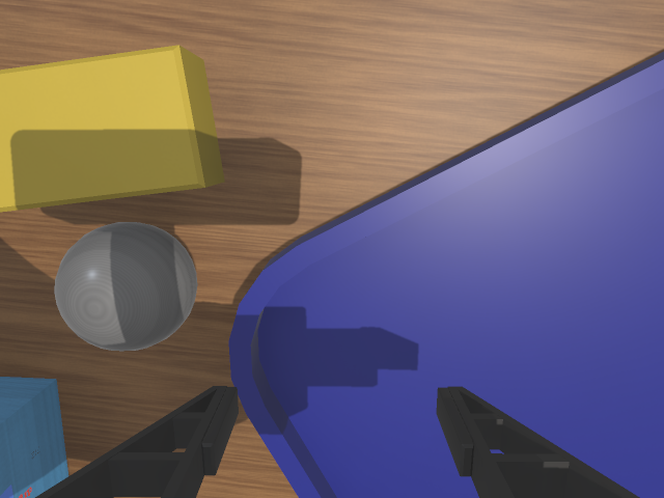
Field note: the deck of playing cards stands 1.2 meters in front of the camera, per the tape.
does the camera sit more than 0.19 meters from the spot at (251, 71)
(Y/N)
N.

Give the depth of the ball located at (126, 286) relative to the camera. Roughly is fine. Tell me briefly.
The camera sees the ball located at (126, 286) at a depth of 0.12 meters.

